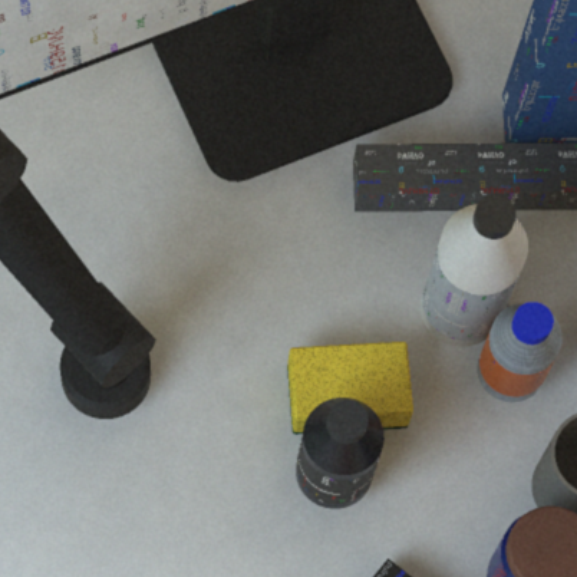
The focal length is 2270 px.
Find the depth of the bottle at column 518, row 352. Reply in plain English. Depth: 1.73 meters.
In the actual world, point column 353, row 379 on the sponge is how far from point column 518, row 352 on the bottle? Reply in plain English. That's roughly 0.13 meters.
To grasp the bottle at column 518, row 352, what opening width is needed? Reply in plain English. Around 0.05 meters, I'd say.
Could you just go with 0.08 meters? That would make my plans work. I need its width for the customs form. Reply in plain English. Just about 0.05 meters.
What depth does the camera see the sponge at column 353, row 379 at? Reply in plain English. It's about 1.78 meters away.
